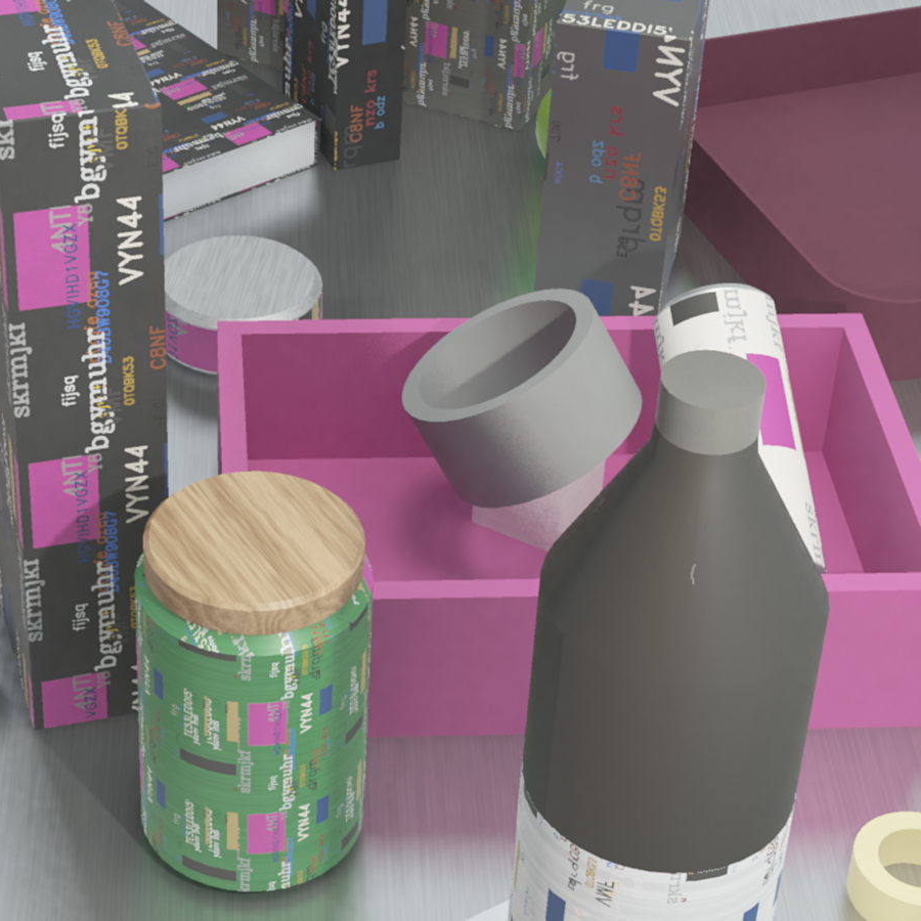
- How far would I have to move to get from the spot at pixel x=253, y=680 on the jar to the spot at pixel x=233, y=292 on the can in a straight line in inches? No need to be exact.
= 15
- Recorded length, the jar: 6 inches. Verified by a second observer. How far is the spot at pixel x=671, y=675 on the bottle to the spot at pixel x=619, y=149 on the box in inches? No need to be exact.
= 21
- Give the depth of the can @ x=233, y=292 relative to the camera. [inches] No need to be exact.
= 47
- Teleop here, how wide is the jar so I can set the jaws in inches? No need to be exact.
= 3
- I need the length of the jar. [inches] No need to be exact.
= 6
